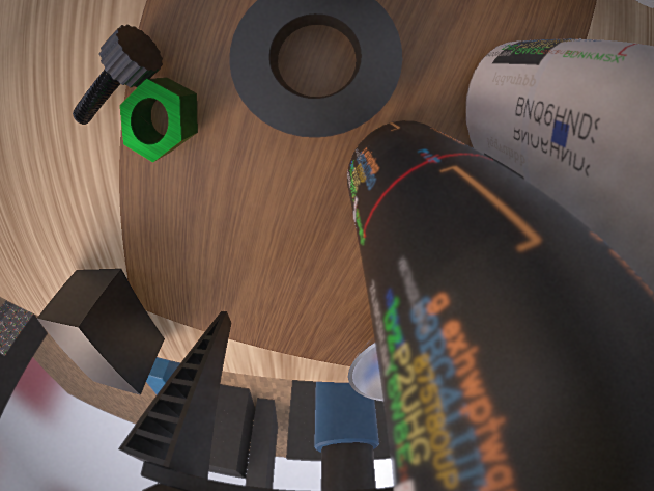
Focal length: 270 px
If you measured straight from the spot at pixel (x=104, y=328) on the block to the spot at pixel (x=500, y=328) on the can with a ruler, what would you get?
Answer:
19.7 cm
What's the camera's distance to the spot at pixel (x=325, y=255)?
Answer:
14.7 cm
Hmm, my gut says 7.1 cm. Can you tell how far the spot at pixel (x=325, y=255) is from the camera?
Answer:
14.7 cm
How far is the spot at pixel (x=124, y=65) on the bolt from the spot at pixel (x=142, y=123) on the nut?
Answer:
3.3 cm
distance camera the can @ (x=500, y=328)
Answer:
2.4 cm
